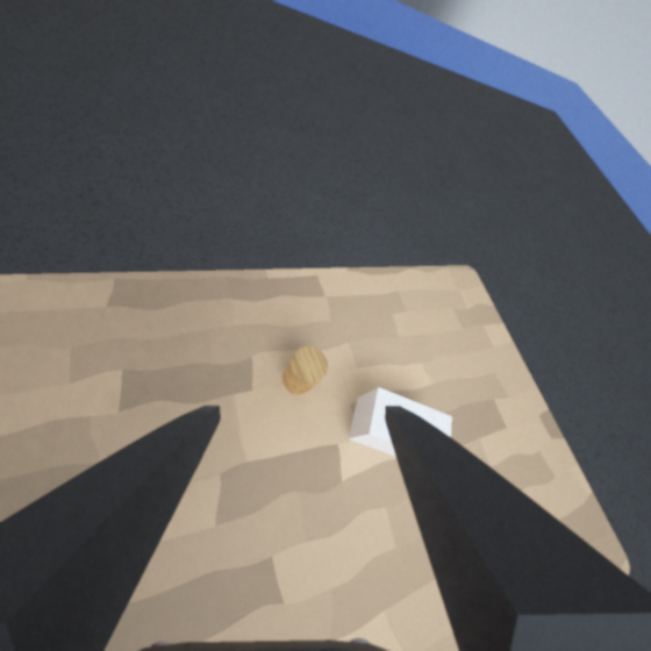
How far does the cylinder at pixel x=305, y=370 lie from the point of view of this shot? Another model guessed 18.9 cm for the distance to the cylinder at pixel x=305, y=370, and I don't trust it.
about 21.9 cm

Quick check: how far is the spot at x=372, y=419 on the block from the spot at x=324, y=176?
about 34.5 cm

